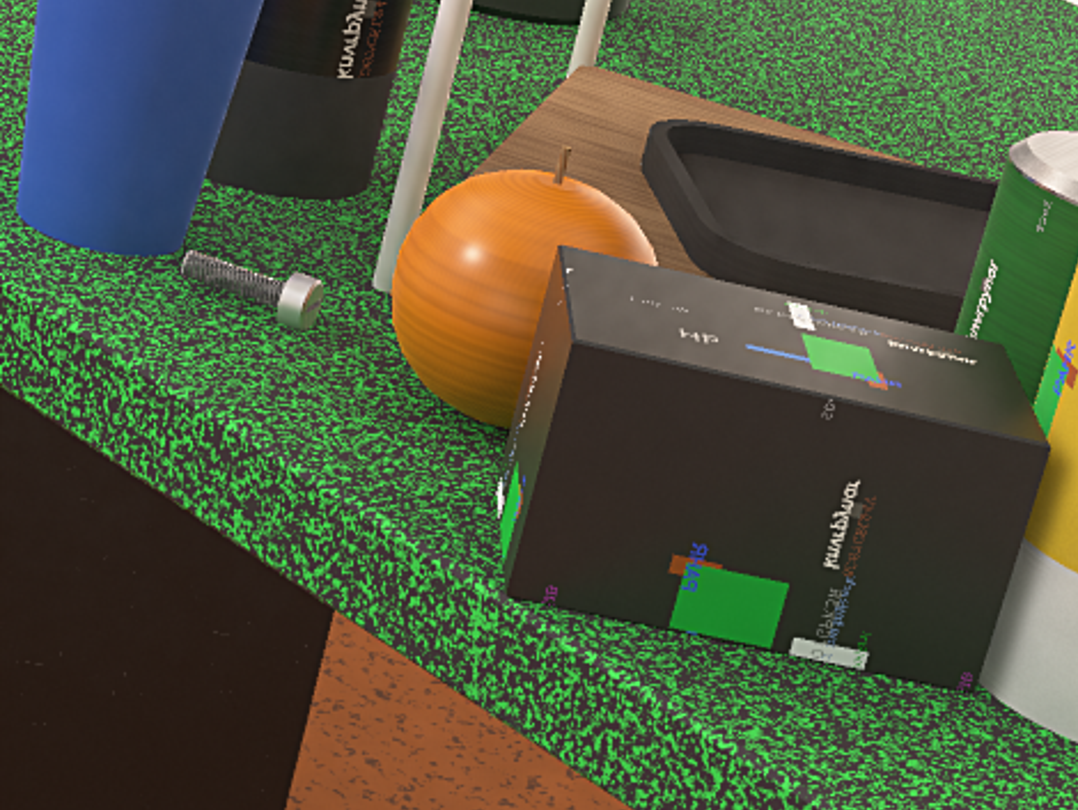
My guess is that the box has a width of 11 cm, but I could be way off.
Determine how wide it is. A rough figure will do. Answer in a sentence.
Width-wise, the box comes in at 13 cm.
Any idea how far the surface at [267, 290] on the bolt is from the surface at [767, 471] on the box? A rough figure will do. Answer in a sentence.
Measured point to point, the surface at [267, 290] on the bolt and the surface at [767, 471] on the box are 20 cm apart.
